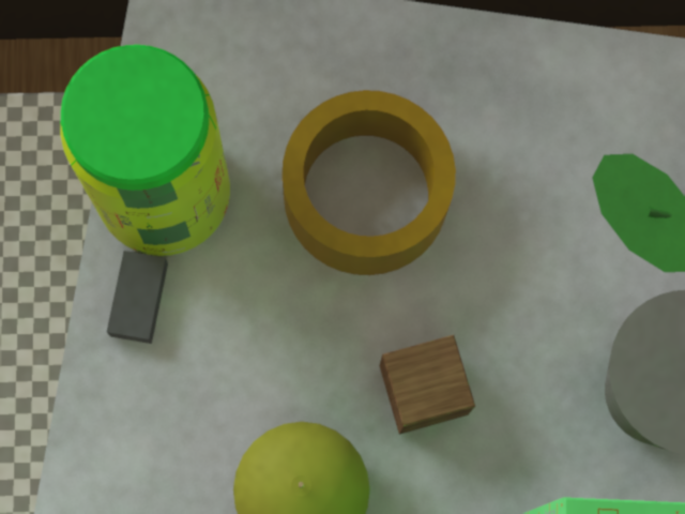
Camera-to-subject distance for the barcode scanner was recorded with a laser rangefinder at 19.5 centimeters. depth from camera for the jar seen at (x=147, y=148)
The distance from the camera to the jar seen at (x=147, y=148) is 71.9 centimeters.
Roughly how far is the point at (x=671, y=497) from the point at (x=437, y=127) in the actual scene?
From the point at (x=671, y=497) to the point at (x=437, y=127) it is 25.5 centimeters.
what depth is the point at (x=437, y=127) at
The point at (x=437, y=127) sits 83.1 centimeters from the camera.
